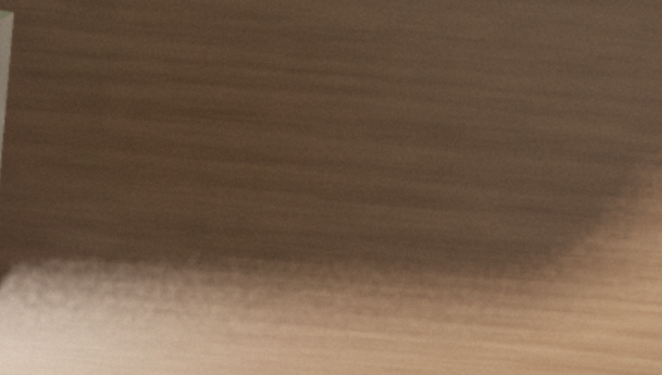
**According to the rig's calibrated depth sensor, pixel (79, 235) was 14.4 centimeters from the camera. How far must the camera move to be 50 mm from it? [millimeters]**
94 mm.

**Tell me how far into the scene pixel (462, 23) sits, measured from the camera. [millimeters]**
~140 mm.

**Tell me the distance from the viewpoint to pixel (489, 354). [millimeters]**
~160 mm.

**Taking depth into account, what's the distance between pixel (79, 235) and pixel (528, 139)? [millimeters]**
~75 mm.

